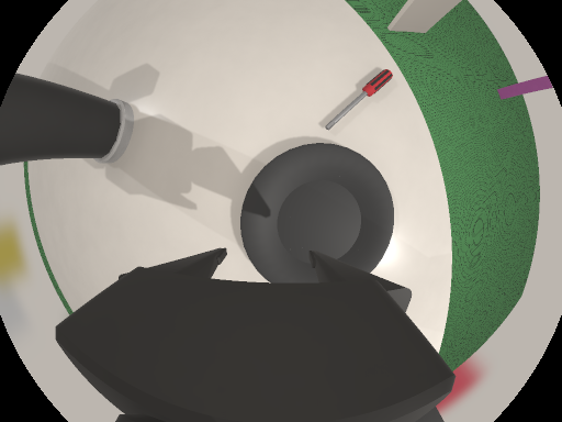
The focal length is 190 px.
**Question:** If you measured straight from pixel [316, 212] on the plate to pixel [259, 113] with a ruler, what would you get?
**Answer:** around 11.5cm

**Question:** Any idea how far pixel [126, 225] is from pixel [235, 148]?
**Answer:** around 18.4cm

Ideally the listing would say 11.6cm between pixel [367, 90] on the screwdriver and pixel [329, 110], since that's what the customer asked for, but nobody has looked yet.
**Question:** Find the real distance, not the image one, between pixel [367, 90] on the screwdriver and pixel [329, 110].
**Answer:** around 4.8cm

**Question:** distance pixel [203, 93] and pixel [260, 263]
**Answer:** around 19.2cm

